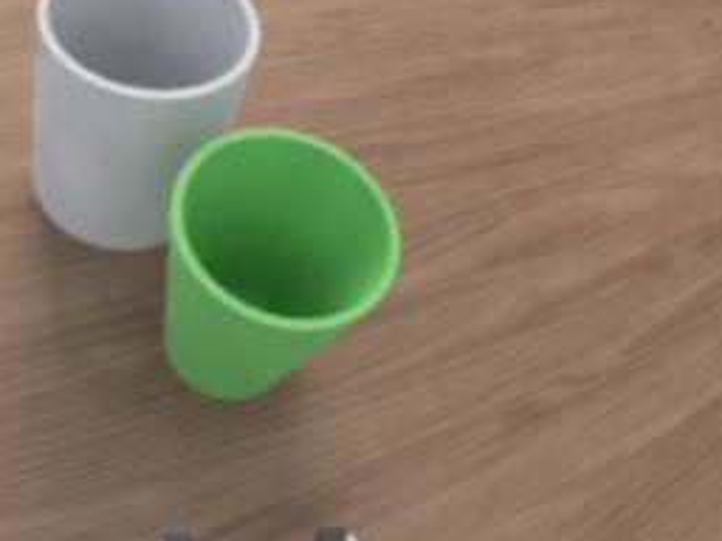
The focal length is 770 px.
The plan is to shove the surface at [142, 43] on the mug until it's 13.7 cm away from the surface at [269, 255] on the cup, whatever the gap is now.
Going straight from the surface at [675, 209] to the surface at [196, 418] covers 32.1 cm.
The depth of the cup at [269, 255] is 29.6 cm.
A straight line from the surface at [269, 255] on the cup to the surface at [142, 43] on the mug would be 10.7 cm long.
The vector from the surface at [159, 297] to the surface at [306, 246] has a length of 6.6 cm.
